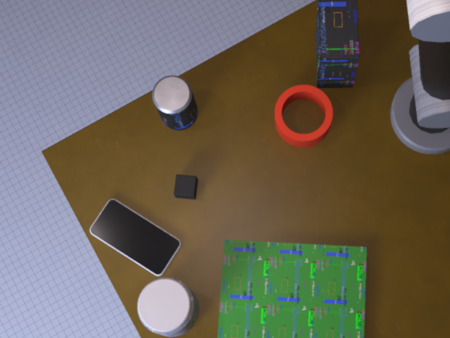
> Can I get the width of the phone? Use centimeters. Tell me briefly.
7 centimeters wide.
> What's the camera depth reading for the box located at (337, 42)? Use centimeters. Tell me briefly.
157 centimeters from the camera.
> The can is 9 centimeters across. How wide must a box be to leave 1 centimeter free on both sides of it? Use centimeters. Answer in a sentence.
That would be 11 centimeters.
